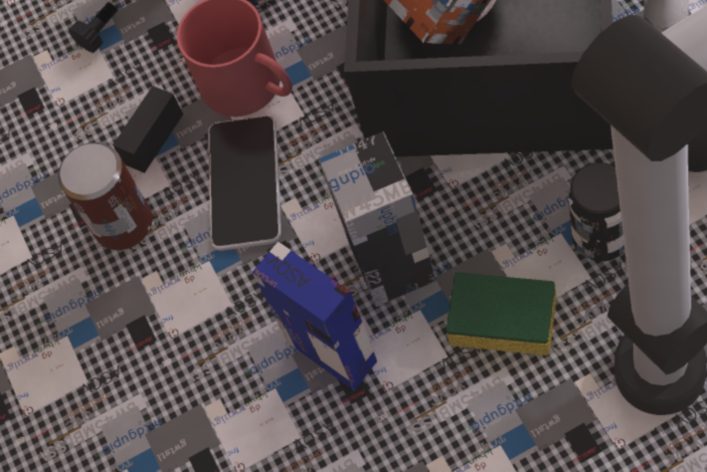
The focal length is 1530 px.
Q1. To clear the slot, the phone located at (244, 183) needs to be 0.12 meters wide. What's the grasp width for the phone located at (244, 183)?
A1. 0.08 meters

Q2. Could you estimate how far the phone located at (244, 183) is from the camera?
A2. 1.63 meters

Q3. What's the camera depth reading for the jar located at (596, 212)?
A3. 1.45 meters

